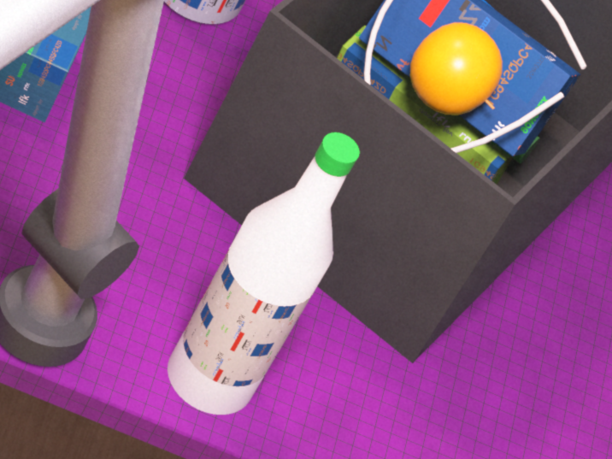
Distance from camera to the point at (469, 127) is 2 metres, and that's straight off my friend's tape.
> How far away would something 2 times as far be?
4 metres.
